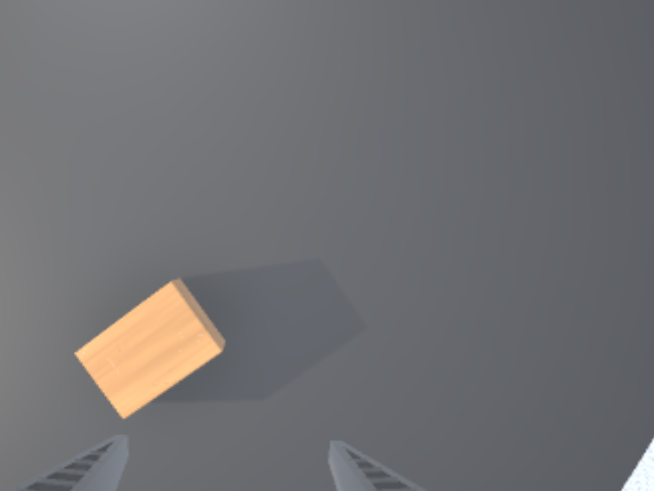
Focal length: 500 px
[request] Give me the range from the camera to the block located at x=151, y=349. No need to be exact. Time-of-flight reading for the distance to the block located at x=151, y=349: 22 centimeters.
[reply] 22 centimeters
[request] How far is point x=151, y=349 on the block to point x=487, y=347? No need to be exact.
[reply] 19 centimeters
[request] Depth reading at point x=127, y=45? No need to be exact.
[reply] 25 centimeters
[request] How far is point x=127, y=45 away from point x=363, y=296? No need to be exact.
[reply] 19 centimeters
